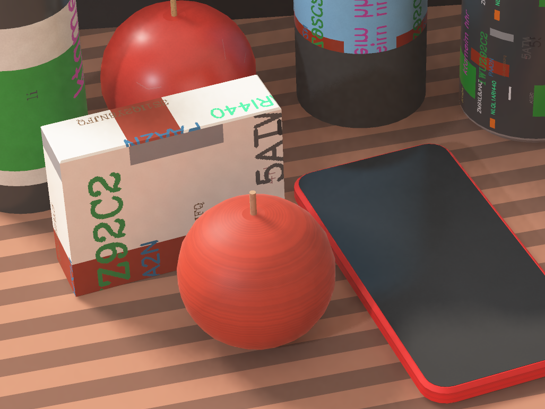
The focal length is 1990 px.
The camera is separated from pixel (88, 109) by 36.2 inches.
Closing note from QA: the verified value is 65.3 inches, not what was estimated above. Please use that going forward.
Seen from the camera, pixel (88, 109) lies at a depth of 65.3 inches.
